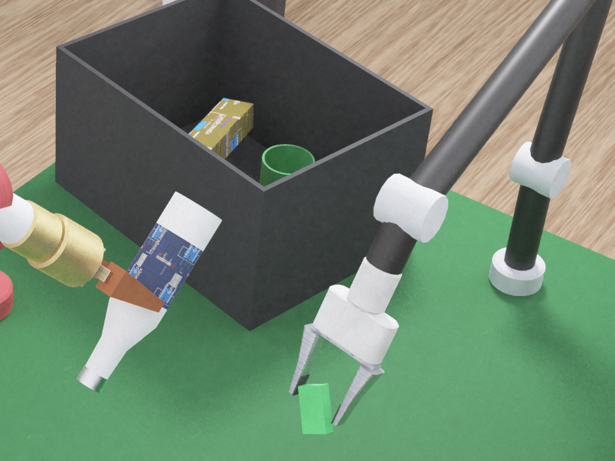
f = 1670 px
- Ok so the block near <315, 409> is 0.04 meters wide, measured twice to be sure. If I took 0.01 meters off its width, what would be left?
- 0.03 meters
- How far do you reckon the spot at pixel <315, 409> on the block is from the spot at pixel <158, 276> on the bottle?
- approx. 0.27 meters
